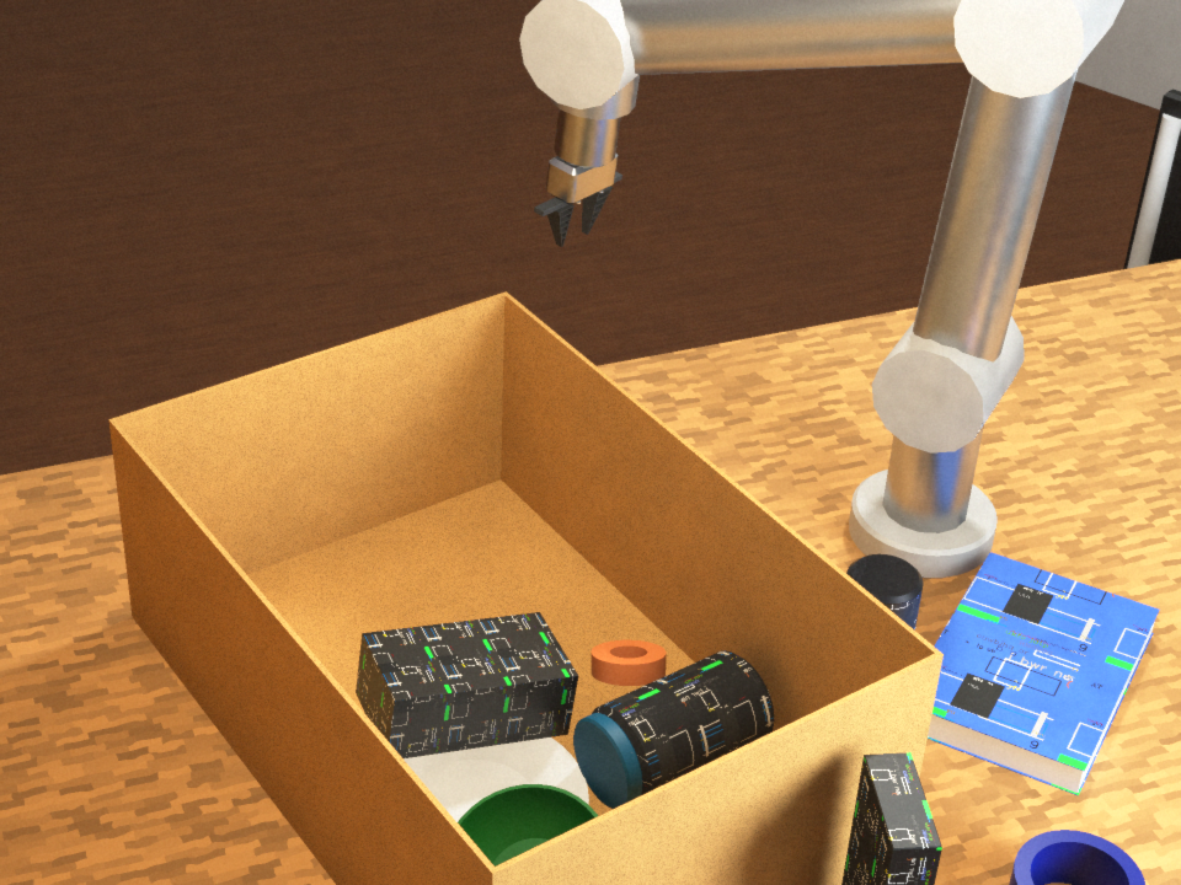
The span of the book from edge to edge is 16 cm.
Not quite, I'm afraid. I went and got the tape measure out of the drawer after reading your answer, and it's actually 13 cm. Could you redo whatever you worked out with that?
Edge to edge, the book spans 13 cm.
